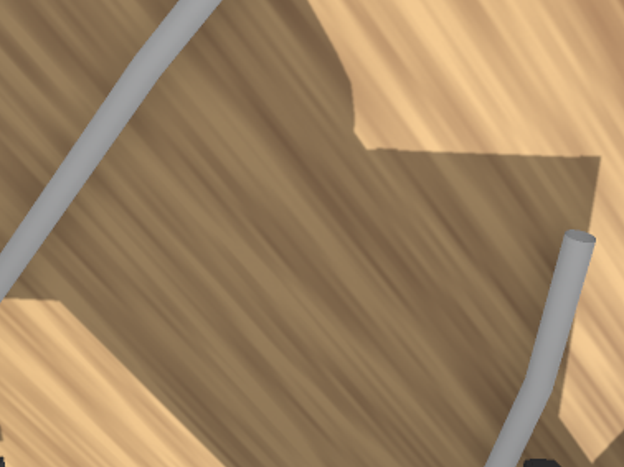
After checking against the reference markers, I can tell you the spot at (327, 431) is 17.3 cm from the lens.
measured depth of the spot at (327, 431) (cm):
17.3
